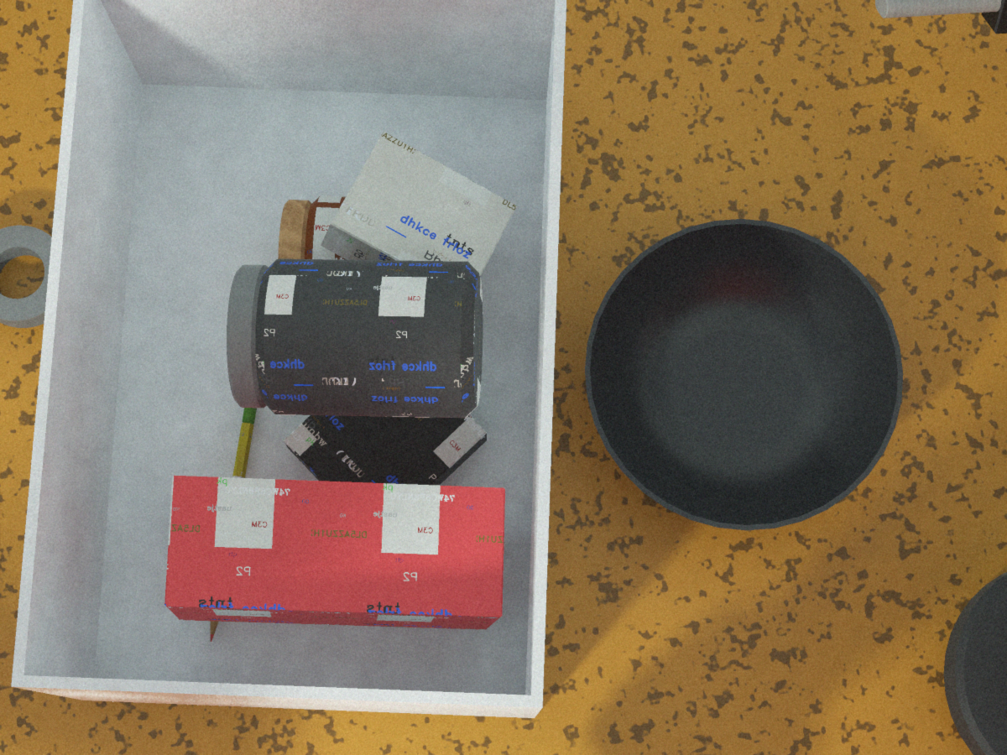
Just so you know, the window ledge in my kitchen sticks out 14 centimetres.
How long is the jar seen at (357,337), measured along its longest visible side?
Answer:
13 centimetres.
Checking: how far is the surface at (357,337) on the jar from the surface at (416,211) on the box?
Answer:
11 centimetres.
